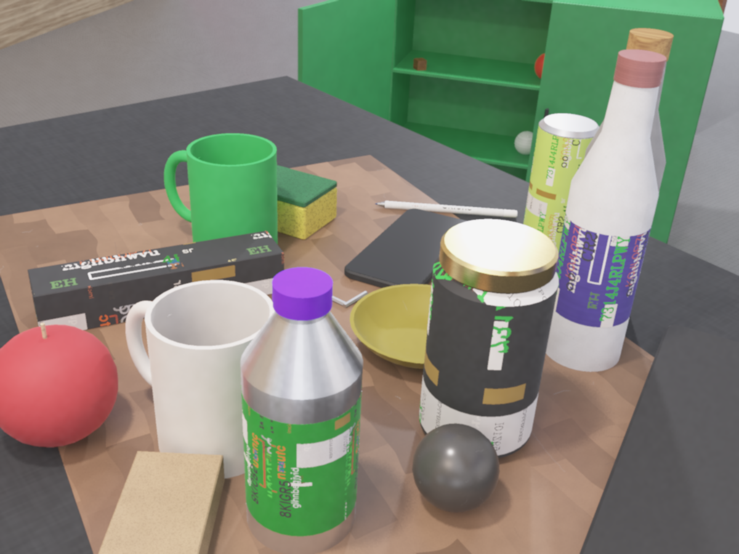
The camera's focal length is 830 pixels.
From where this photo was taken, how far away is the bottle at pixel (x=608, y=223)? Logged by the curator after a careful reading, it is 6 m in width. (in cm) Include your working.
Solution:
6 m can't be right, so I'll go by the picture.
Physical size ≈ 5.8 cm
Edge pixels: (568, 199), (652, 219)
Size in the image = √((652 − 568)² + (219 − 199)²) = 86 px
Depth = focal length × physical size ÷ size in the image = 830 × 5.8 ÷ 86 = 56.0 cm
